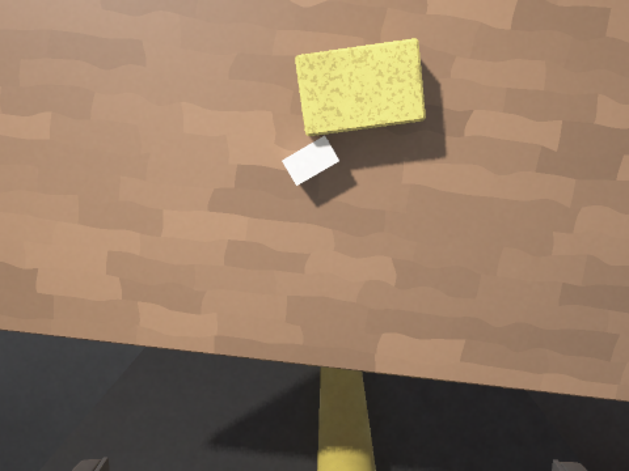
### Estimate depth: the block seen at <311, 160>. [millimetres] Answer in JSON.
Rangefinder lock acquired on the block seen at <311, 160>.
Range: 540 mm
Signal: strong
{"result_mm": 540}

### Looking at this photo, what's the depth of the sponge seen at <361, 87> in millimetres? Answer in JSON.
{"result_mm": 509}

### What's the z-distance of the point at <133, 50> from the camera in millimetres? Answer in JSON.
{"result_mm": 550}

